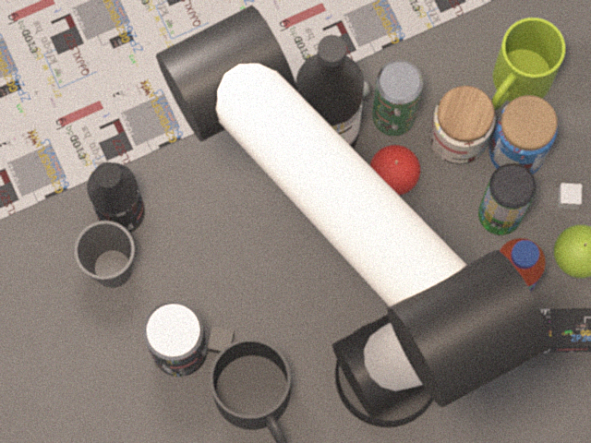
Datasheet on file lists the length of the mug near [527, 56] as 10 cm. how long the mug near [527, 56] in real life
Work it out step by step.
Real size ≈ 10.0 cm, as given
There's nothing to calculate: the length is 10.0 cm.
